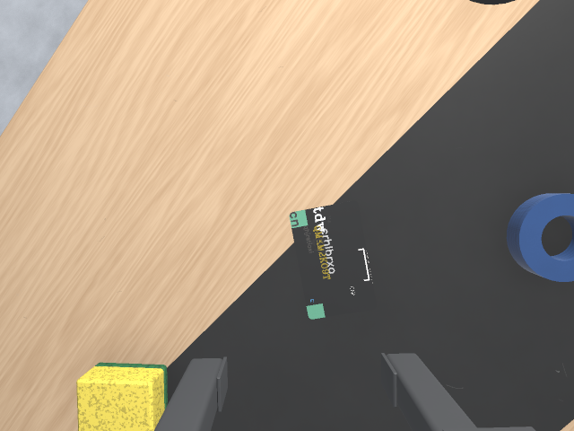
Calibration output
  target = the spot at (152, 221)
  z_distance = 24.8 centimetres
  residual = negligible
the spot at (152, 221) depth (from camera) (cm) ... 24.8
